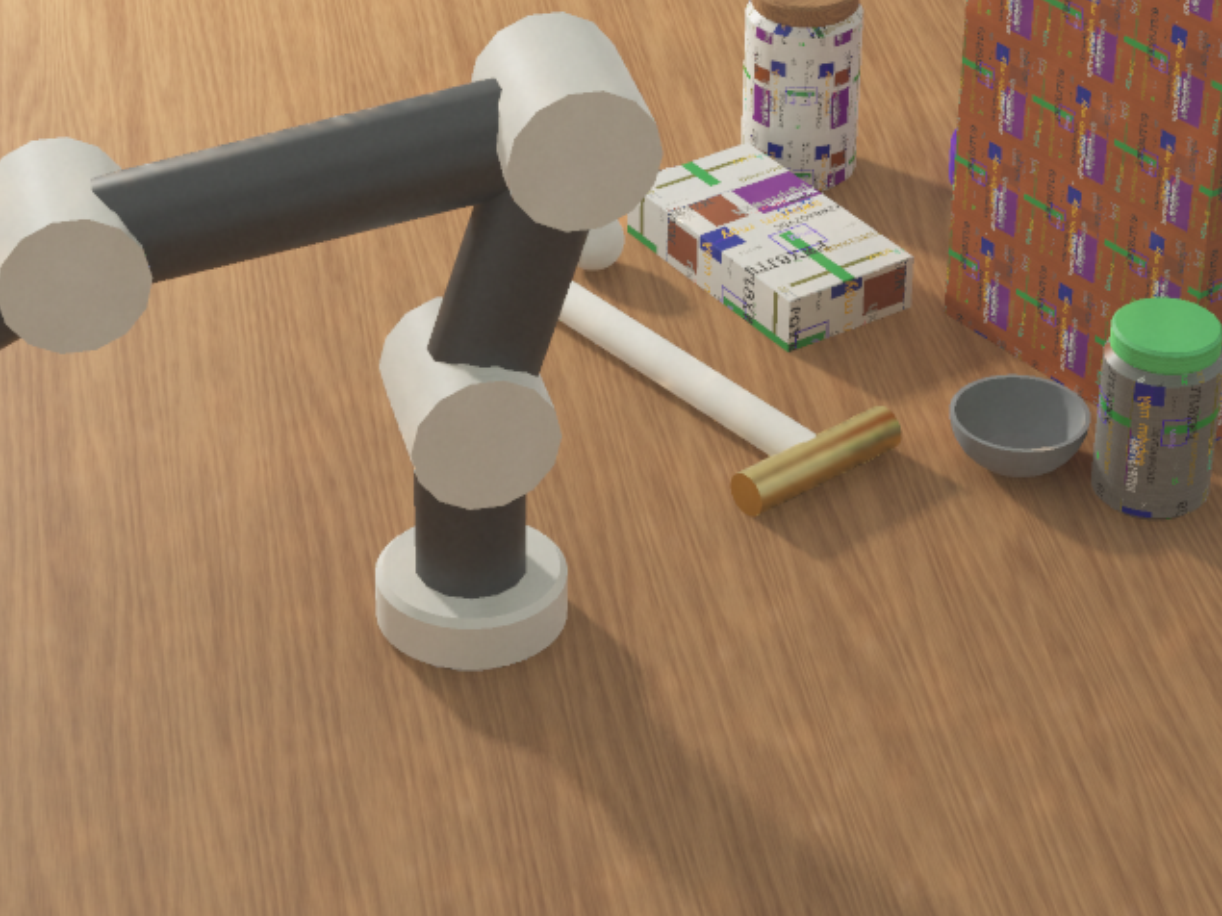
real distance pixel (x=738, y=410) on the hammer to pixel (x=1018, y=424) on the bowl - 17 cm
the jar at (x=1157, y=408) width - 7 cm
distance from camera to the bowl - 213 cm
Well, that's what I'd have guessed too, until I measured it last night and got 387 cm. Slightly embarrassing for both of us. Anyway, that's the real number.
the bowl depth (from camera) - 387 cm
